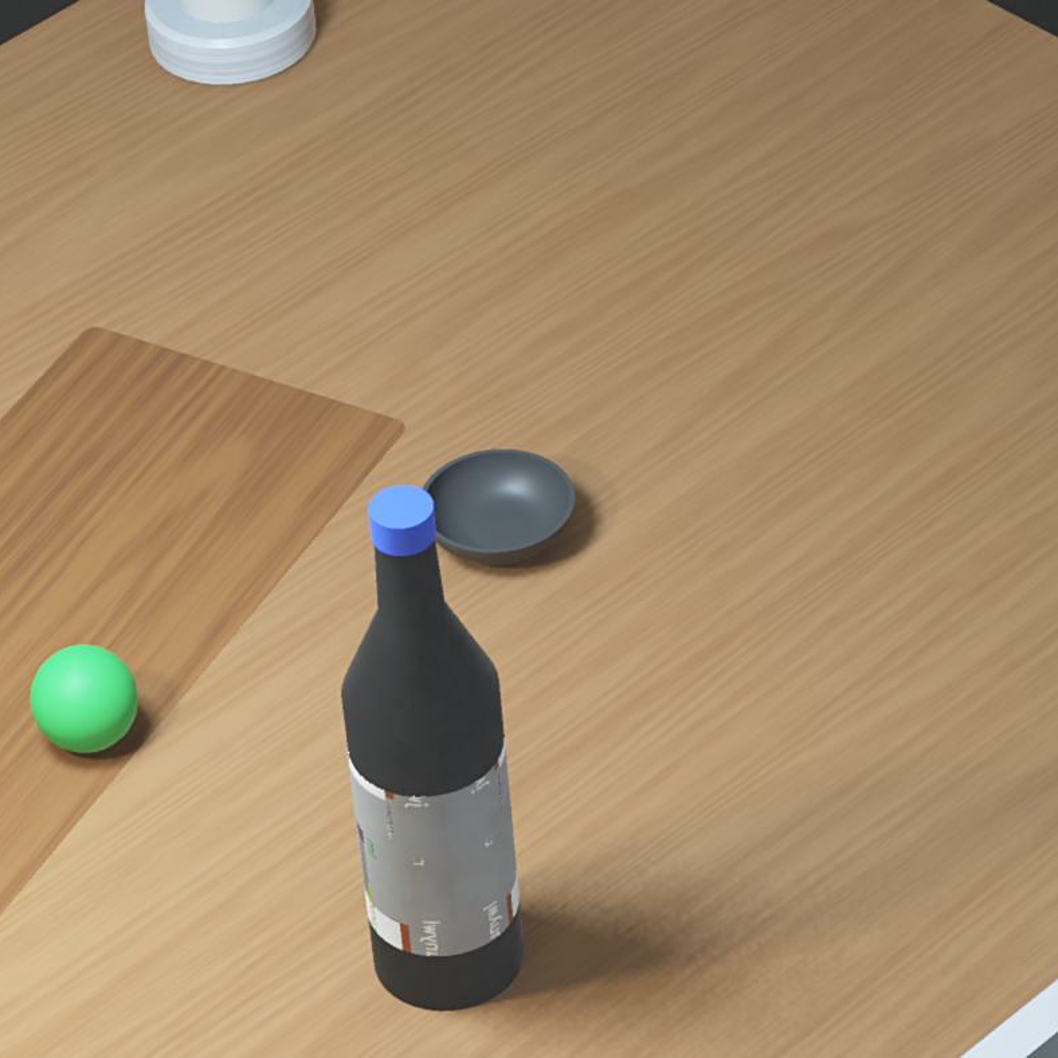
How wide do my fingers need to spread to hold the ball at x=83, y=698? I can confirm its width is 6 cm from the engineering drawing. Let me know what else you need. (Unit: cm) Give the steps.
Actual size = 6.0 cm (given)
Answer: 6.0 cm
